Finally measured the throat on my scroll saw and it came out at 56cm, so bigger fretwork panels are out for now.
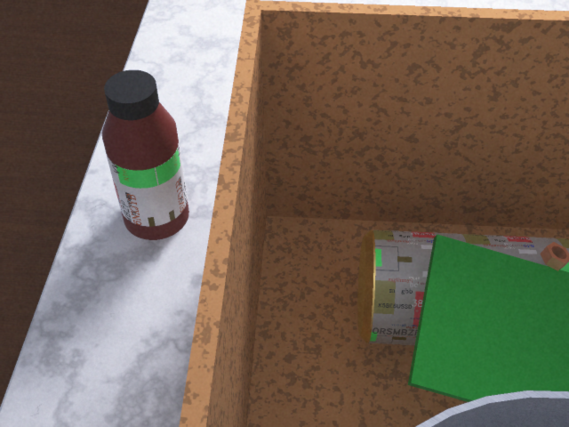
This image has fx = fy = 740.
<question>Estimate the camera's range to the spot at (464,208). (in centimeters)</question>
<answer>about 49.4cm</answer>
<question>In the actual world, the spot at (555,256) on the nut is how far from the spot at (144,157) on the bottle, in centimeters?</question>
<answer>about 23.9cm</answer>
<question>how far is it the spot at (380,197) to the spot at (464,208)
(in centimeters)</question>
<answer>about 5.7cm</answer>
